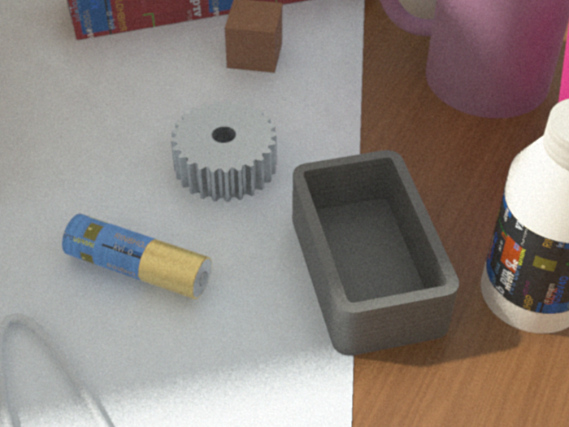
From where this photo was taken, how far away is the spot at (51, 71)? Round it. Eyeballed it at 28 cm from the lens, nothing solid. About 55 cm.
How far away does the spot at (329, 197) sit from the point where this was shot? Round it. Roughly 47 cm from the viewpoint.
